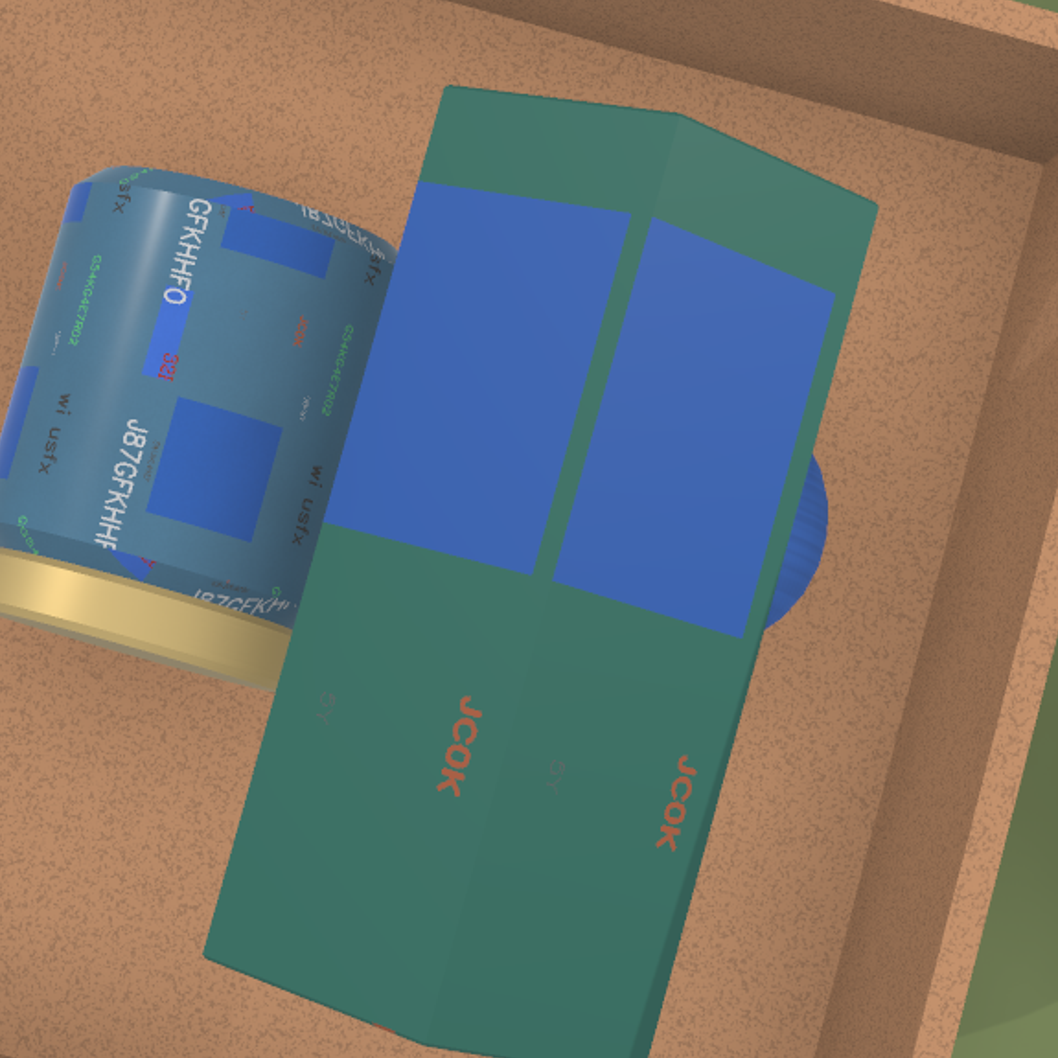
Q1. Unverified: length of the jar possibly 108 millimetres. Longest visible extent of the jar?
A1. 110 millimetres.

